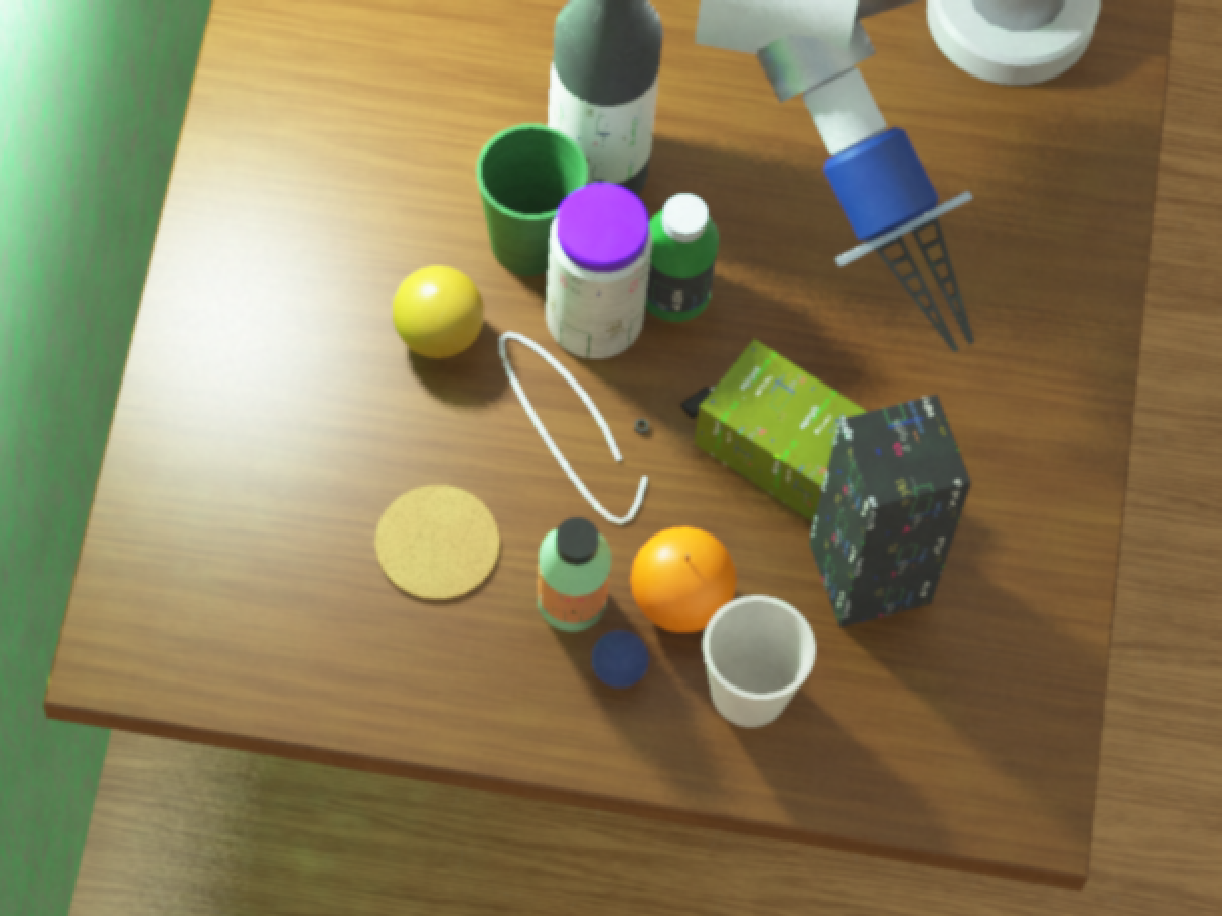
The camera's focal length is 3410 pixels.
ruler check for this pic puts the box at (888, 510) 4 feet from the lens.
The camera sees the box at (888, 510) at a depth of 4 feet.
